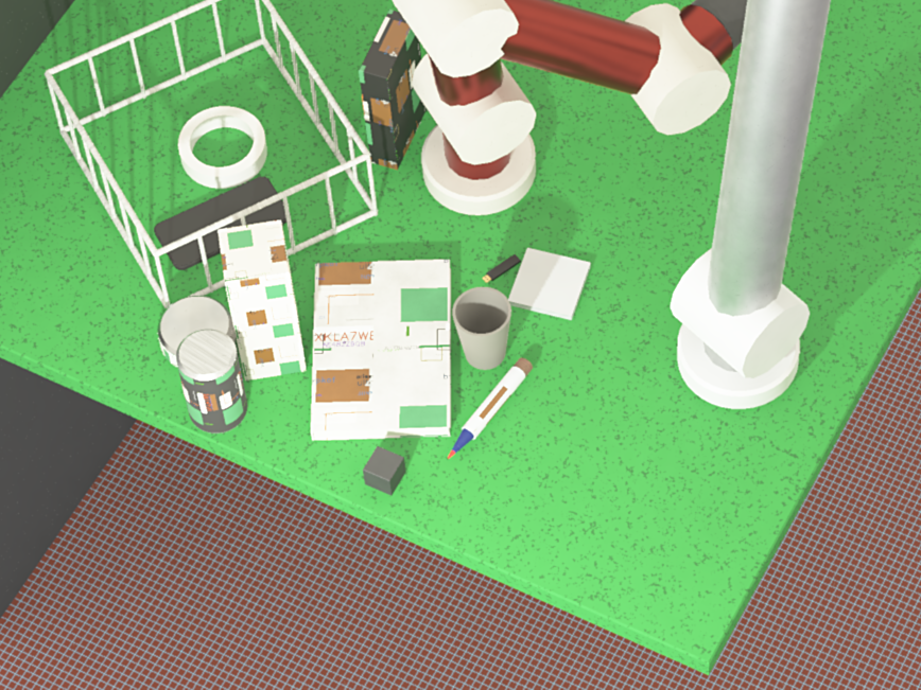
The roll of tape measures 0.1 meters across.
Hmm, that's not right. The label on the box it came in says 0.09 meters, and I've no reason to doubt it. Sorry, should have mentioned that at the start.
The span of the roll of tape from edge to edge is 0.09 meters.
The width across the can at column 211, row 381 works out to 0.06 meters.
